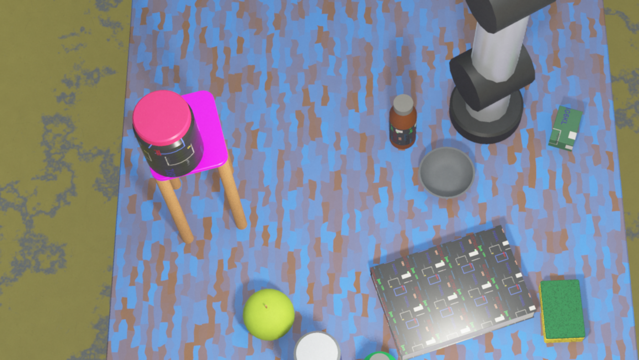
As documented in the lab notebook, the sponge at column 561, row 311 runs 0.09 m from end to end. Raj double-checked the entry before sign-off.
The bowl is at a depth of 1.89 m.
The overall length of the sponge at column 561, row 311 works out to 0.09 m.
